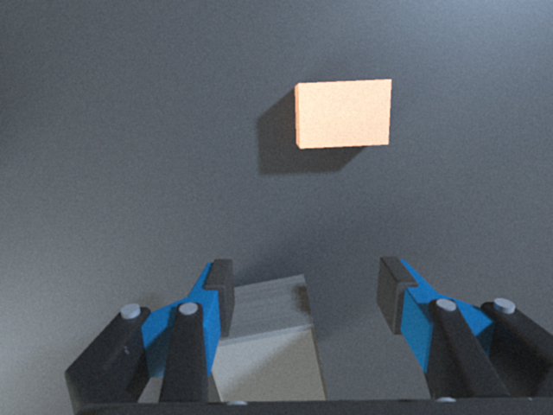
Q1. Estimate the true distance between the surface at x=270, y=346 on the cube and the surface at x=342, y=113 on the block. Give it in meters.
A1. 0.092

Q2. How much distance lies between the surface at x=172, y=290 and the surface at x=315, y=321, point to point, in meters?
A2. 0.074

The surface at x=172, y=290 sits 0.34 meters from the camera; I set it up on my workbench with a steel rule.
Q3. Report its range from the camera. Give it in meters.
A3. 0.34

